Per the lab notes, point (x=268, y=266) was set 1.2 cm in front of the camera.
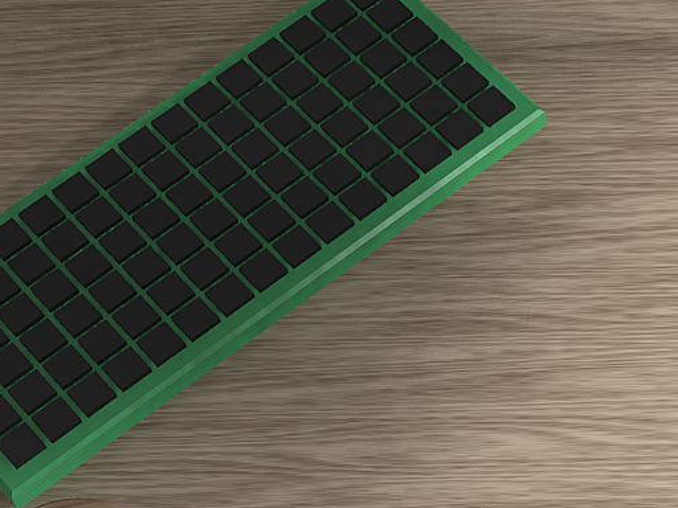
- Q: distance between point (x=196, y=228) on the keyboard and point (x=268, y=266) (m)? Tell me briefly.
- ~0.04 m
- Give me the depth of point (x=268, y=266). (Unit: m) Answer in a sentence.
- 1.2 cm can't be right. It looks like about 1.24 m.
